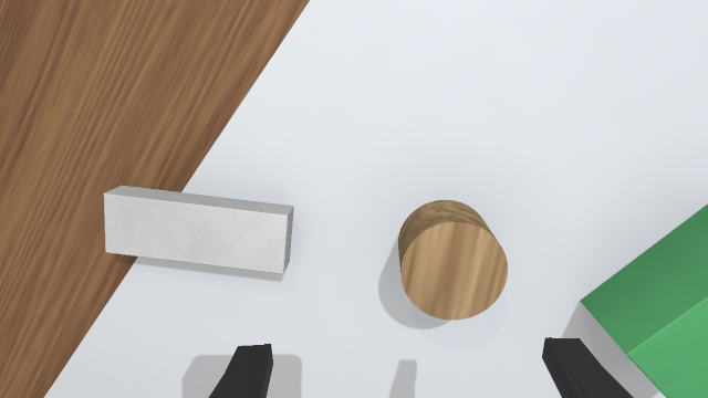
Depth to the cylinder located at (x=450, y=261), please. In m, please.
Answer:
Approximately 0.182 m.
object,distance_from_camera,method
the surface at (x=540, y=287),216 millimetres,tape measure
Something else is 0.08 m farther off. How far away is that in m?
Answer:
Going by the figure you gave, it's 0.296 m.
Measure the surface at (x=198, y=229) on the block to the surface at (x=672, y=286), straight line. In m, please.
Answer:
0.188 m
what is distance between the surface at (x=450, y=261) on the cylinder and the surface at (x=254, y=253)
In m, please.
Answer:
I get 0.081 m.
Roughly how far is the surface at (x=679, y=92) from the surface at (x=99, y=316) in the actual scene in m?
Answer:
It comes to 0.274 m.
